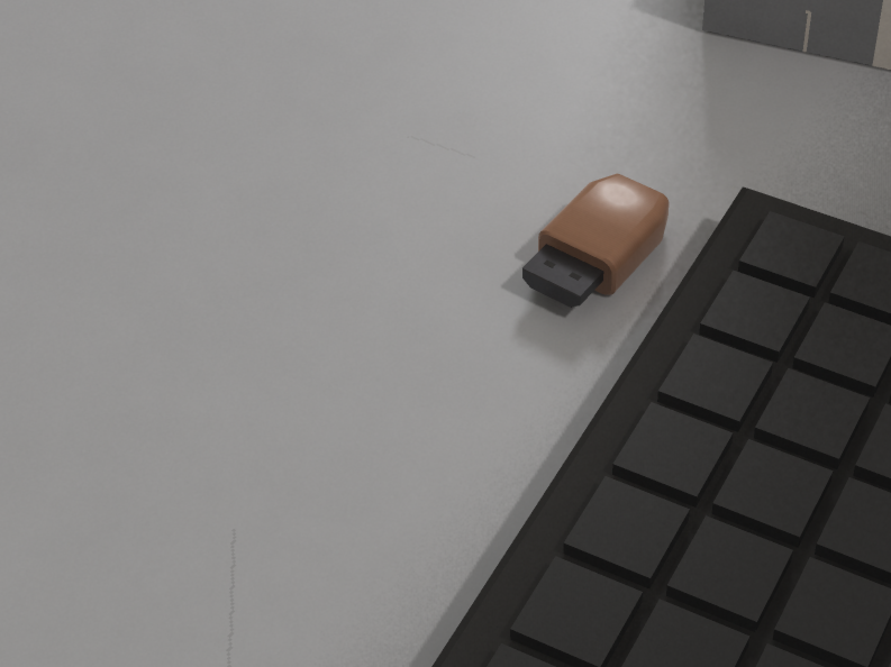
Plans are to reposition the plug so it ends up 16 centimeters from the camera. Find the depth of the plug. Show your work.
Actual size ~ 2.0 cm
Opposite edges: (564, 208), (630, 274)
Size in pixels = sqrt((630 - 564)**2 + (274 - 208)**2) = 93 px
Focal length ~ 1790 px
Distance = focal length * actual size / size in pixels = 1790 * 2.0 / 93 = 38.5 cm
